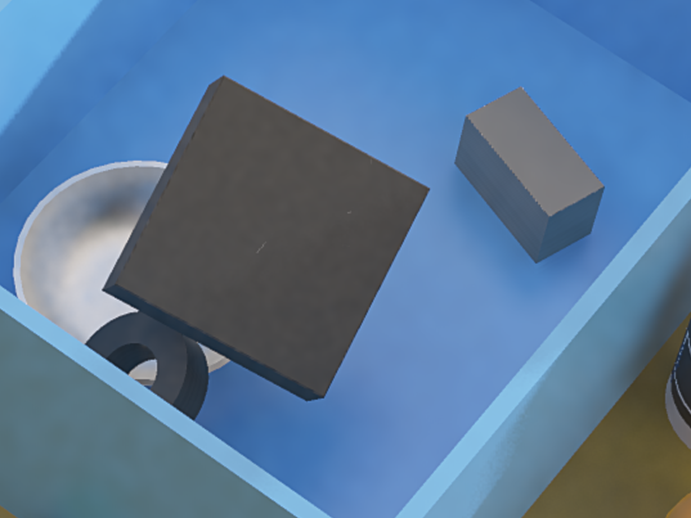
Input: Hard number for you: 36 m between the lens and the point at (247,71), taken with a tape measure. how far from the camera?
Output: That 36 m doesn't fit this picture. I'd estimate 1.83 m.
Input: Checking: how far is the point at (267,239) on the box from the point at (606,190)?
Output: About 0.24 m
